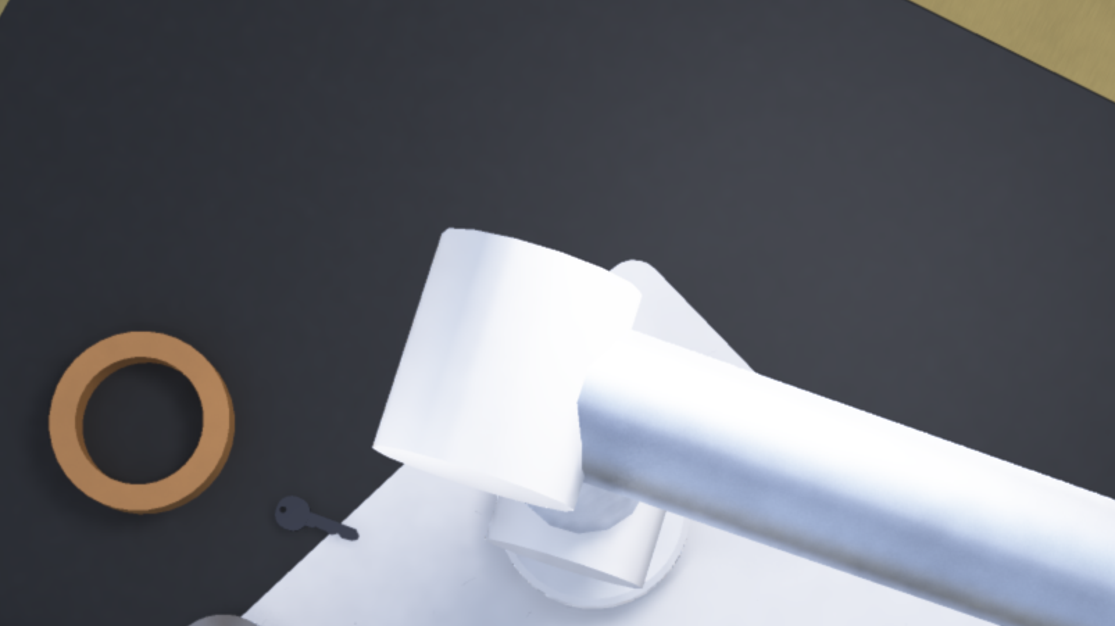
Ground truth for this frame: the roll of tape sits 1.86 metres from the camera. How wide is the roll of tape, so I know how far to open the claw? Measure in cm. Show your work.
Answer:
Distance = 186.0 cm (given)
Opposite edges: (77, 358), (206, 488)
Size in the image = √((206 − 77)² + (488 − 358)²) = 183 px
Focal length ≈ 2980 px
Actual size = distance × size in the image ÷ focal length = 186.0 × 183 ÷ 2980 = 11.4 cm
